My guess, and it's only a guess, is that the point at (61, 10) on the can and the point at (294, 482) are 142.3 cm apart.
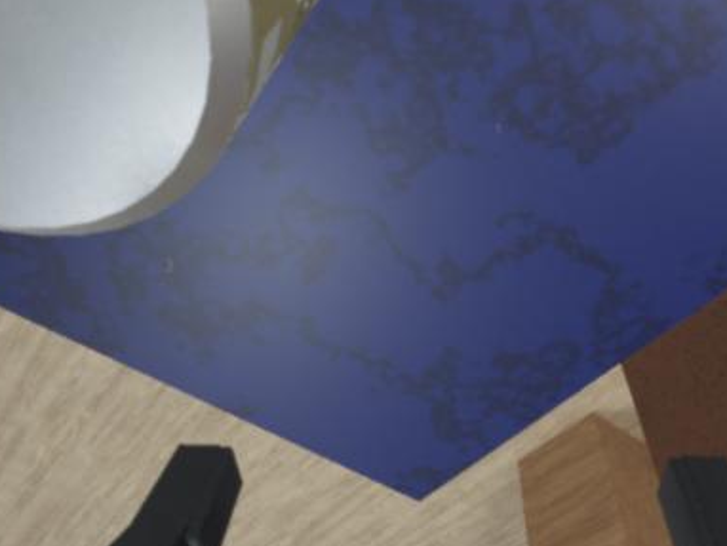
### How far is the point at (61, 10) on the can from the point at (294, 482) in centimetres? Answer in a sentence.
The vector from the point at (61, 10) on the can to the point at (294, 482) has a length of 166.2 cm.

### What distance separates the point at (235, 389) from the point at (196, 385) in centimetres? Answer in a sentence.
Going straight from the point at (235, 389) to the point at (196, 385) covers 1.7 cm.

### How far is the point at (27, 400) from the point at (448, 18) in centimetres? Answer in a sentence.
The Euclidean distance from the point at (27, 400) to the point at (448, 18) measures 159.2 cm.

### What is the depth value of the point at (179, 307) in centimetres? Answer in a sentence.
The point at (179, 307) sits 25.4 cm from the camera.

